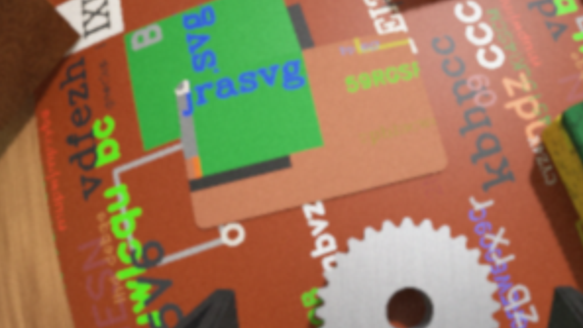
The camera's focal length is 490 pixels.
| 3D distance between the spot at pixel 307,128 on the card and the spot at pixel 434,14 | 0.064 m. |
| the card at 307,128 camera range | 0.165 m. |
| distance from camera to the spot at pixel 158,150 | 0.171 m. |
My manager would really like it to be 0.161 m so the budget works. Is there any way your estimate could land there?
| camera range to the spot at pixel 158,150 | 0.171 m. |
